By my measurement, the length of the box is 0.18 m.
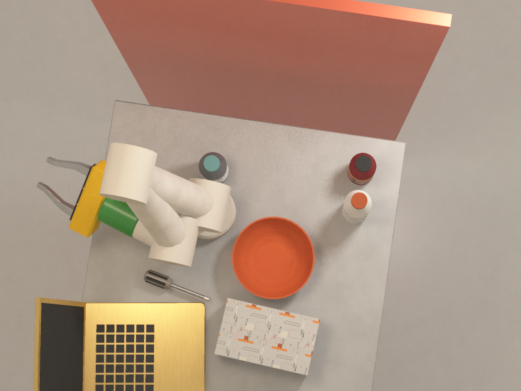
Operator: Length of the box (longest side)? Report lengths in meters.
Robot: 0.18 m.
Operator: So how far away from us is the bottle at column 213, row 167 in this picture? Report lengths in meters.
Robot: Around 2.34 m.
